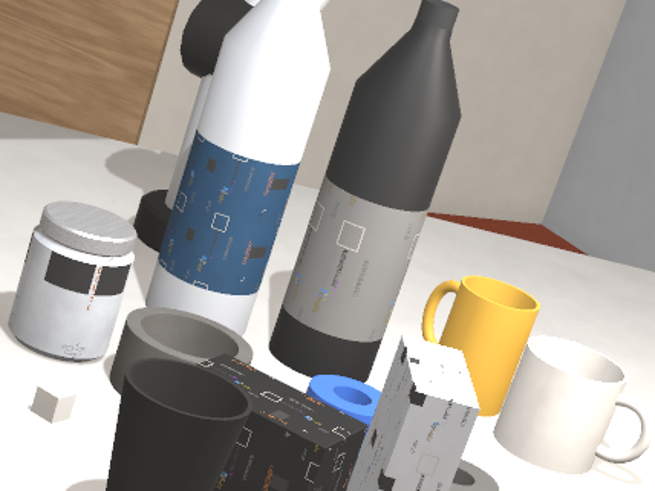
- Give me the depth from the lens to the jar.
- 4.5ft
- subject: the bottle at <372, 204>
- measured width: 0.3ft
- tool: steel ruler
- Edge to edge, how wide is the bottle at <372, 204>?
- 0.3ft
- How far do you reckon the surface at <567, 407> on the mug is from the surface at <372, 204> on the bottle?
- 0.8ft
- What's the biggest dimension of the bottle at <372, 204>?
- 1.1ft
